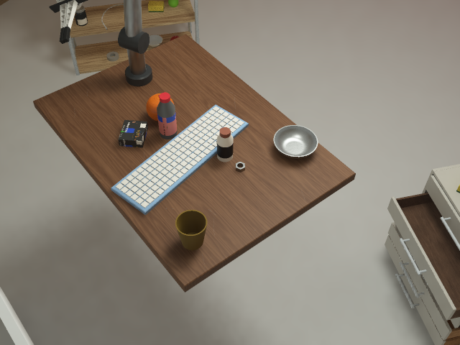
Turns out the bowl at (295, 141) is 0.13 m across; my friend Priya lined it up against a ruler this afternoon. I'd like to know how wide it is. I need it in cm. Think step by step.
Physical span: about 13.0 cm (your figure)
There's nothing to calculate: the width is 13.0 cm.
